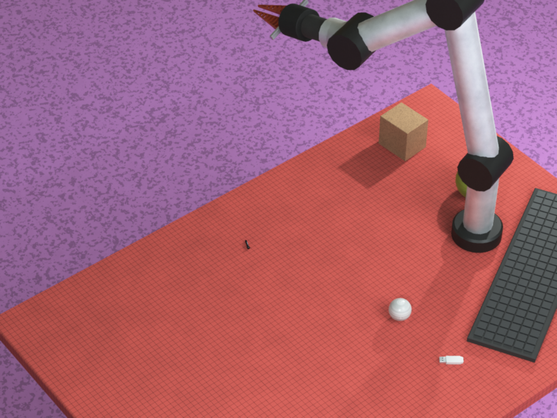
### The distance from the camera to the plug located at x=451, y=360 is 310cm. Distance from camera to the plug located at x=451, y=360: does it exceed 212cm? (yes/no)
Yes.

